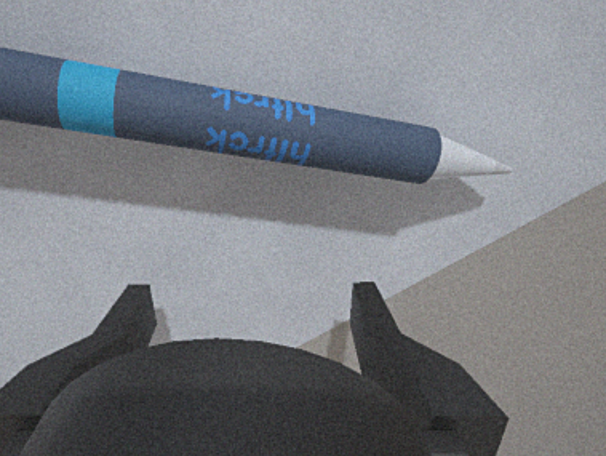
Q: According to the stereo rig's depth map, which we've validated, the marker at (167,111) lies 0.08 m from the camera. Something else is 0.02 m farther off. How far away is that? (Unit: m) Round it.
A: 0.1 m
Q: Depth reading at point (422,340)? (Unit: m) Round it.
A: About 0.16 m
